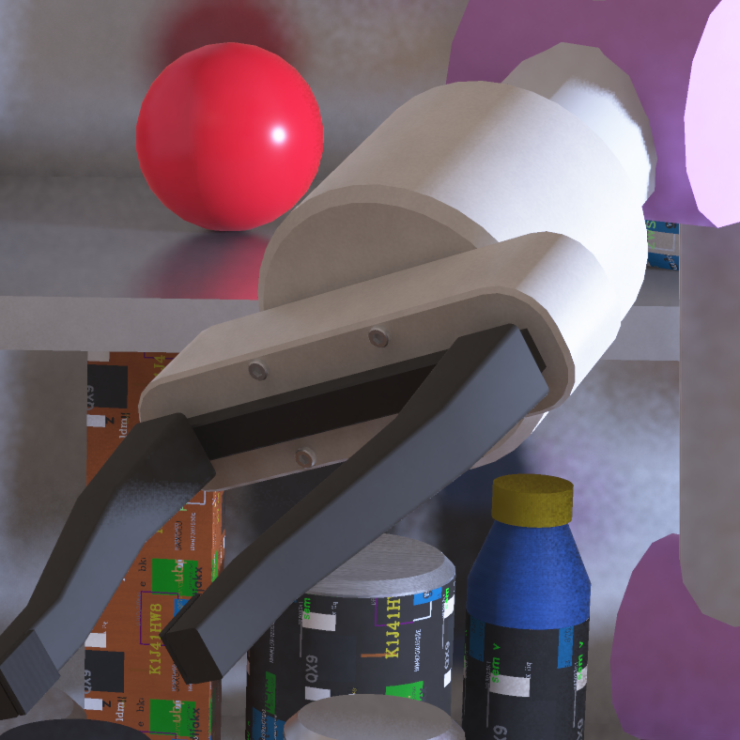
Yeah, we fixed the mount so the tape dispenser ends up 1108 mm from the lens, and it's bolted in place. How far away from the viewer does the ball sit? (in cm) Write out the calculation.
Physical size ≈ 6.5 cm
Opposite edges: (136, 136), (322, 136)
Size in pixels = 322 - 136 = 186 px
Focal length ≈ 2930 px
Depth = focal length · physical size / size in pixels = 2930 · 6.5 / 186 = 102.4 cm
